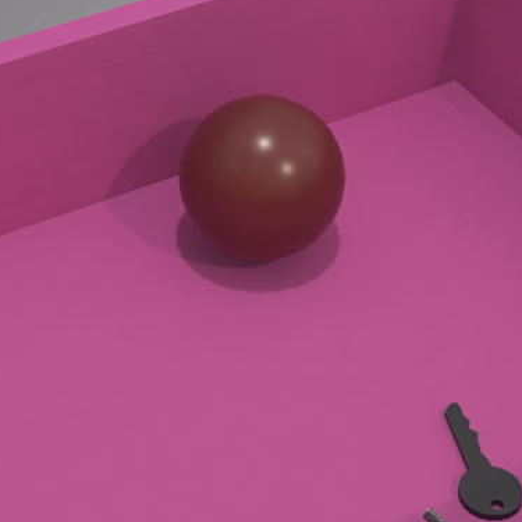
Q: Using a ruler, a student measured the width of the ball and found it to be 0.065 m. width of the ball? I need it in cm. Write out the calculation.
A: True span = 6.5 cm (as stated)
Answer: 6.5 cm
